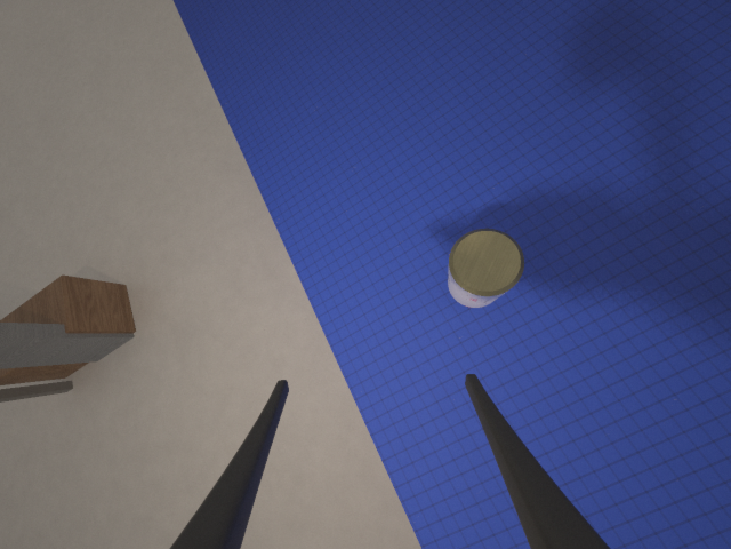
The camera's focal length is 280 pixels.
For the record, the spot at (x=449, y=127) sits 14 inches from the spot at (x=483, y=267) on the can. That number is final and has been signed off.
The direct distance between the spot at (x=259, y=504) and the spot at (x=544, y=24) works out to 75.7 inches.
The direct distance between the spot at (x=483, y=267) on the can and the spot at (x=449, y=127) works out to 14 inches.
